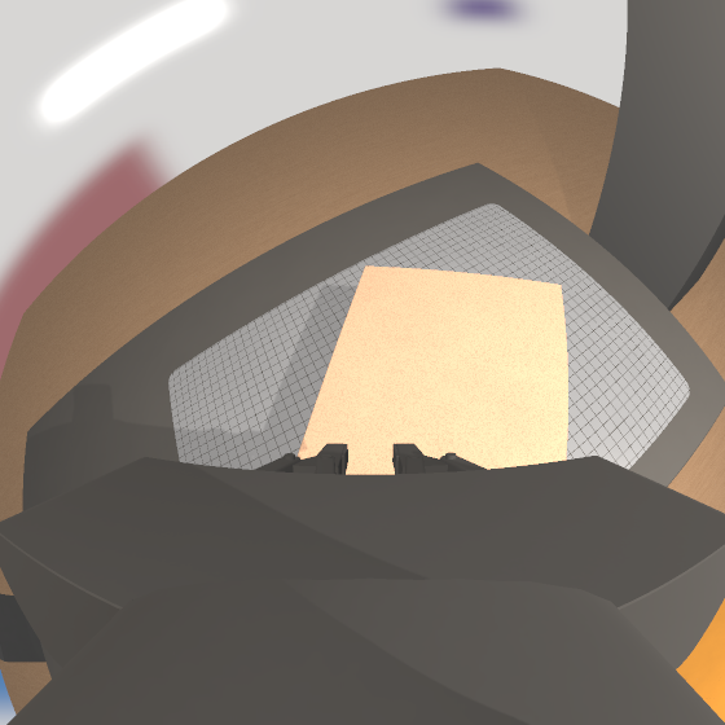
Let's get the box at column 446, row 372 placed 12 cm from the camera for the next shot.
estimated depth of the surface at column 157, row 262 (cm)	209.2
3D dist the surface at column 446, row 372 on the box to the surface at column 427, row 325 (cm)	5
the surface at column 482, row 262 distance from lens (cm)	41.1
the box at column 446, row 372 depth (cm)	26.1
